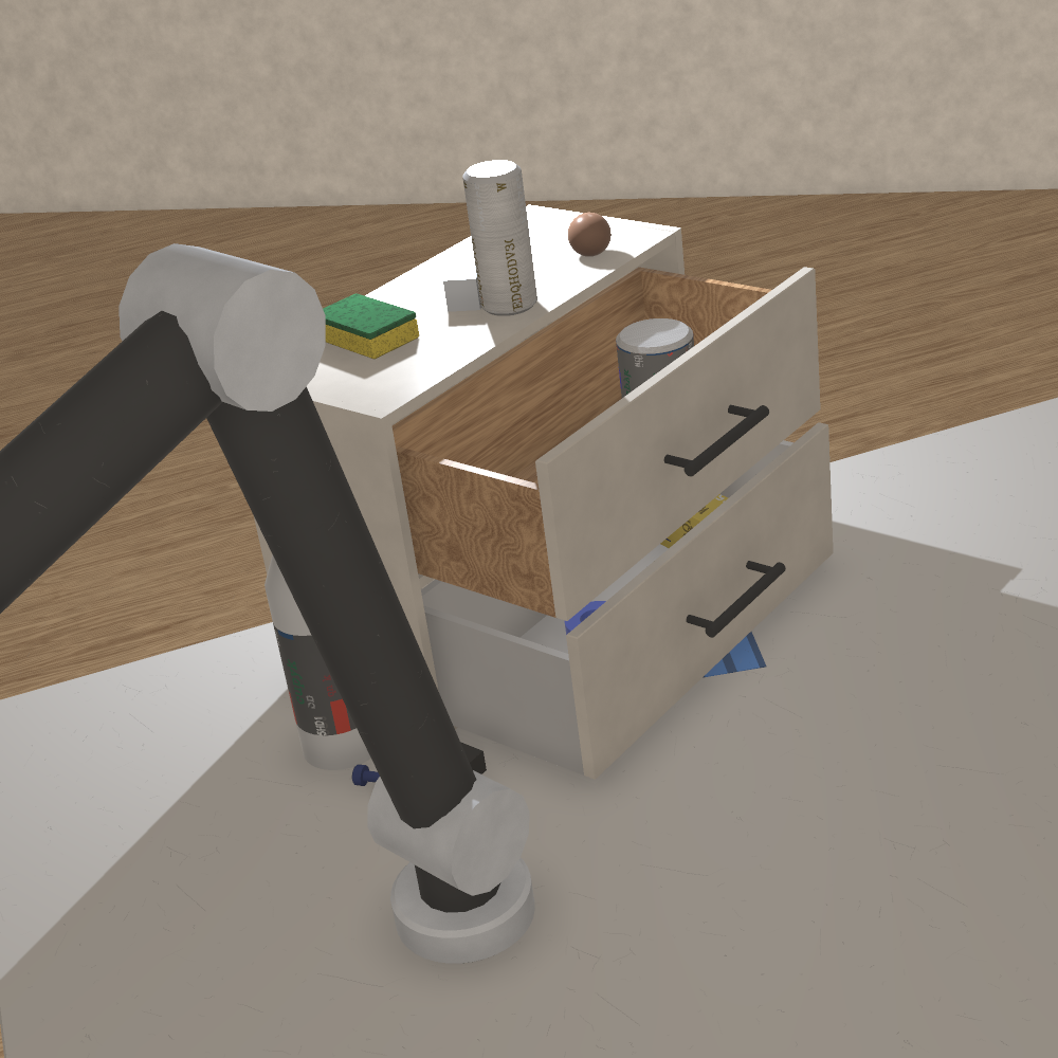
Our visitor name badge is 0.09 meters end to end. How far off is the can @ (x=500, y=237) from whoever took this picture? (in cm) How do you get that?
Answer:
Actual span ≈ 14.0 cm
Edges: (490, 160), (512, 314)
Apparent span = √((512 - 490)² + (314 - 160)²) = 156 px
Focal length ≈ 1760 px
Depth = focal length × actual span / apparent span = 1760 × 14.0 / 156 = 157.9 cm
